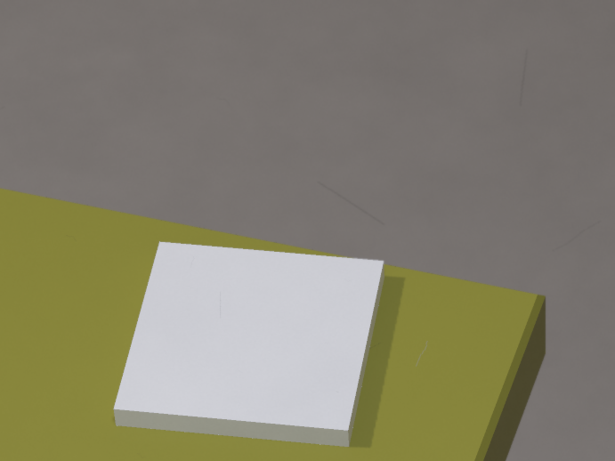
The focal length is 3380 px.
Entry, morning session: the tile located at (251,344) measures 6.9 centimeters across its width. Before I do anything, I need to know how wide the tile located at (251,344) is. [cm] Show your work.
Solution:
Physical size ~ 6.9 cm (given)
No estimate is needed, so the answer is 6.9 cm.
